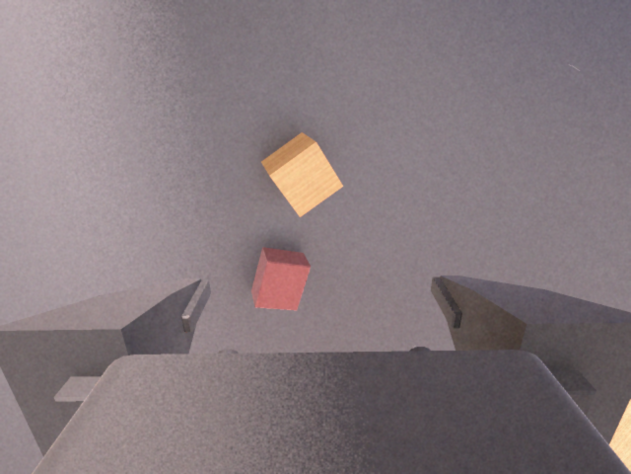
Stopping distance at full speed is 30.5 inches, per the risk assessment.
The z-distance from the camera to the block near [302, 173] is 11.9 inches.
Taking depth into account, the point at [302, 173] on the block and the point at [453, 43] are 7.7 inches apart.
